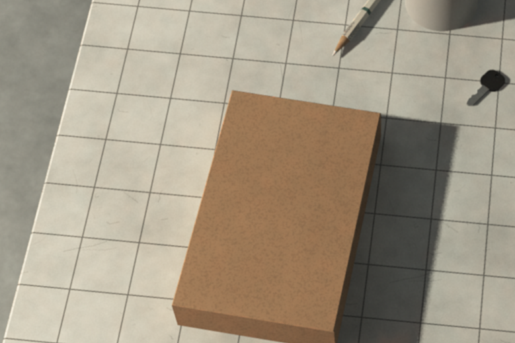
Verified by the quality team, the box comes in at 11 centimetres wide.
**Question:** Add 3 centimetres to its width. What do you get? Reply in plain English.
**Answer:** It works out to 14 centimetres.

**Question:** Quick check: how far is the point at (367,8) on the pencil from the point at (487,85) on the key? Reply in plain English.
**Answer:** The 3D distance between the point at (367,8) on the pencil and the point at (487,85) on the key comes to 11 centimetres.

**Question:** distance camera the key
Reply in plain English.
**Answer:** Seen from the camera, the key lies at a depth of 103.7 centimetres.

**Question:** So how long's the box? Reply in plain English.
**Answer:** The overall length of the box works out to 17.2 centimetres.

